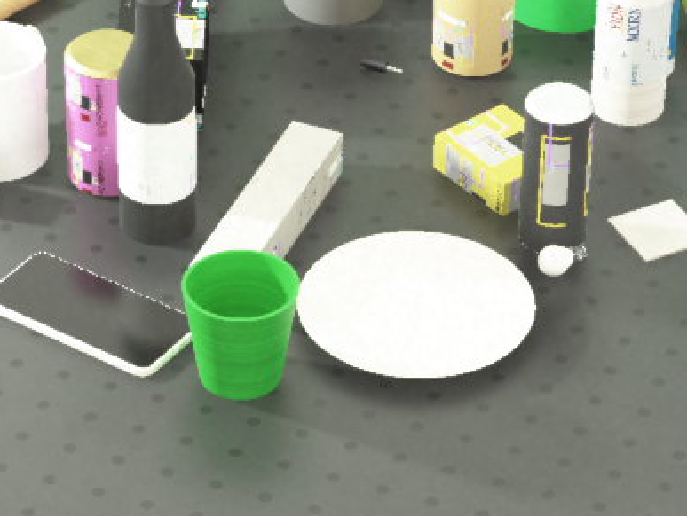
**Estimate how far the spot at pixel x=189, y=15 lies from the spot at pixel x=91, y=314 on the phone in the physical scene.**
0.33 meters

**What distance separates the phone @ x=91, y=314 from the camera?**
2.96 meters

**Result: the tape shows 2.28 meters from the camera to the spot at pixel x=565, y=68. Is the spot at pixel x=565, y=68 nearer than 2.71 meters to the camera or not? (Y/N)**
Y

